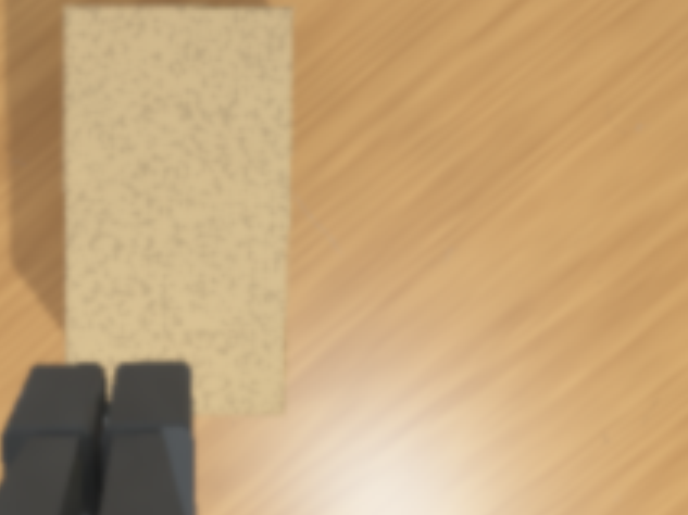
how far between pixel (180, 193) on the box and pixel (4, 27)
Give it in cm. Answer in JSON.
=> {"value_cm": 7.9}
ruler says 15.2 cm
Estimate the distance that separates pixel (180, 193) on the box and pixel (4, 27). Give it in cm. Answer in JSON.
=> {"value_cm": 15.2}
